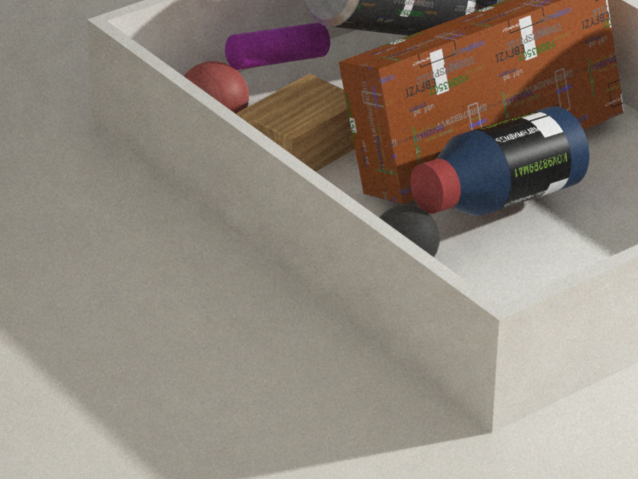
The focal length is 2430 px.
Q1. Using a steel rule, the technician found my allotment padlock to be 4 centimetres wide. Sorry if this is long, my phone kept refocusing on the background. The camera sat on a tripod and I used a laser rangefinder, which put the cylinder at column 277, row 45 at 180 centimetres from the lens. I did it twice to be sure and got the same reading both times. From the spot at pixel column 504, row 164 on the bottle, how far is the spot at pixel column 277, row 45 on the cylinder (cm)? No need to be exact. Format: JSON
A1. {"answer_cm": 24}

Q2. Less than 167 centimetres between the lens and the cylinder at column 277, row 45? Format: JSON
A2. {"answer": false}

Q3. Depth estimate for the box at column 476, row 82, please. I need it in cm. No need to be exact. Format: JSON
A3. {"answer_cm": 172}

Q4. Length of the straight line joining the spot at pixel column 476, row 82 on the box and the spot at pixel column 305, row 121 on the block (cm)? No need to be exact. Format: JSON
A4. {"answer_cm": 13}

